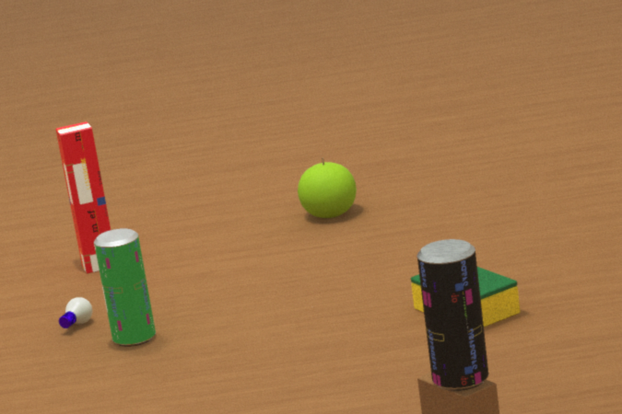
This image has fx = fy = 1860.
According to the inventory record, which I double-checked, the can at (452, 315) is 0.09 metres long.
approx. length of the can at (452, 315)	0.09 metres
